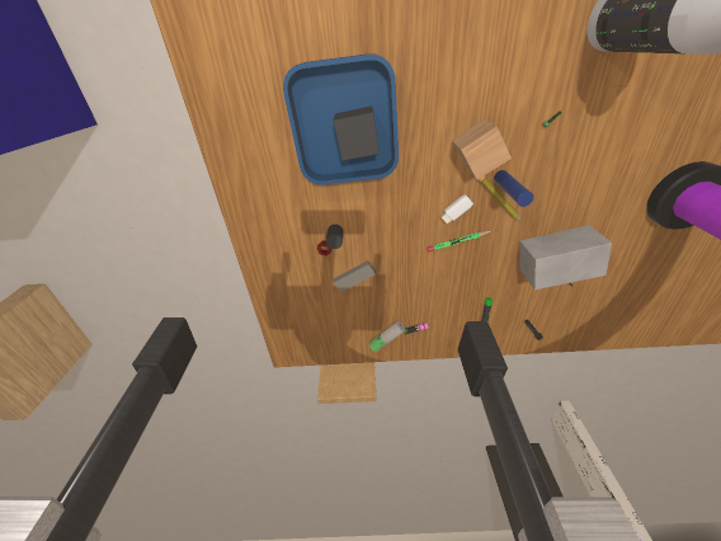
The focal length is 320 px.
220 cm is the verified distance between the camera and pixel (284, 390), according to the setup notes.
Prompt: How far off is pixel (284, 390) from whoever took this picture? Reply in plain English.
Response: 220 cm from the camera.

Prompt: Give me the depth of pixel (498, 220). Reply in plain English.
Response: 45 cm.

